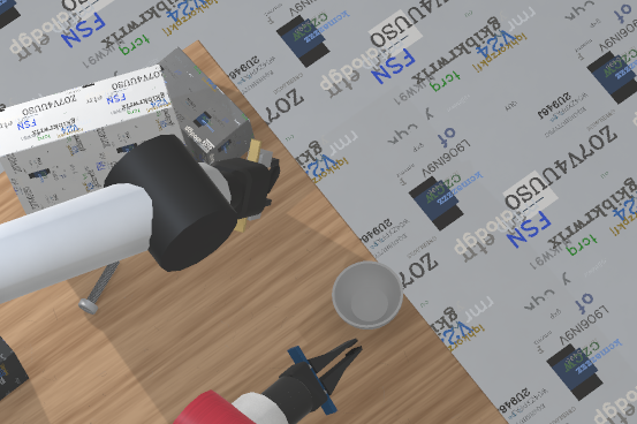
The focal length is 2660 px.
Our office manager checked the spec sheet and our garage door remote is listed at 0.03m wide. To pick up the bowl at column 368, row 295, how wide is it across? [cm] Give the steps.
Depth ≈ 317.5 cm
Opposite edges: (332, 294), (402, 294)
Size in the image = 402 − 332 = 70 px
Actual size = depth × size in the image ÷ focal length = 317.5 × 70 ÷ 2660 = 8.4 cm
